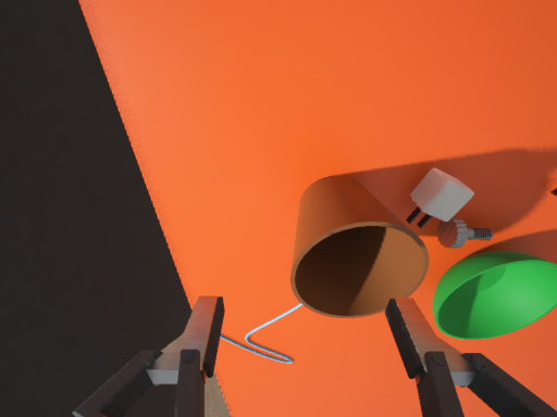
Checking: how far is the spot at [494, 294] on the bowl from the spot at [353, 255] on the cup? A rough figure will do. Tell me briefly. Roughly 8 inches.
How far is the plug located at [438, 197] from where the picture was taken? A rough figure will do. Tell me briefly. The plug located at [438, 197] sits about 8 inches away.
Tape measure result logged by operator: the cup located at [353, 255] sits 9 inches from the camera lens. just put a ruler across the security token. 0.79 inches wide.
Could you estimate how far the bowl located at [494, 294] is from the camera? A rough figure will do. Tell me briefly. 12 inches.
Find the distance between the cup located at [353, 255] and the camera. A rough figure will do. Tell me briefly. That's 9 inches.
